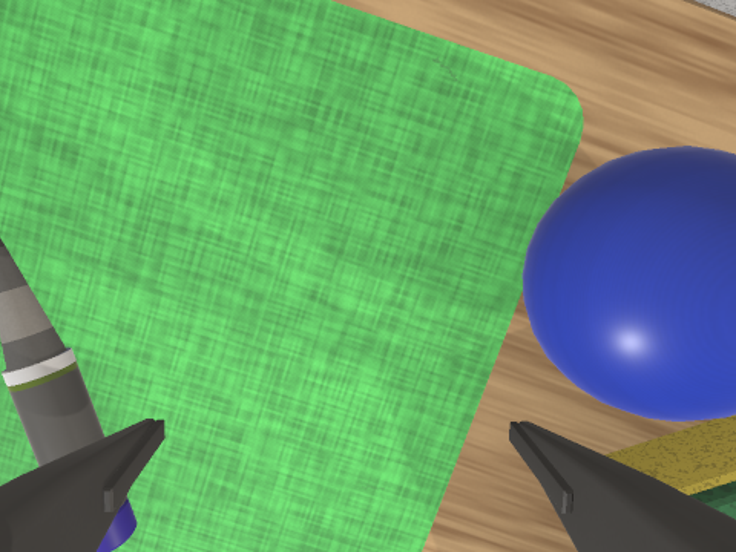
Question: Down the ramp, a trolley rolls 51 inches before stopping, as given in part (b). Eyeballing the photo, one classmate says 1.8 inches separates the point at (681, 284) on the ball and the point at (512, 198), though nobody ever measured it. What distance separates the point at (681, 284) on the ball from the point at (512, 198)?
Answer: Approximately 2.2 inches.

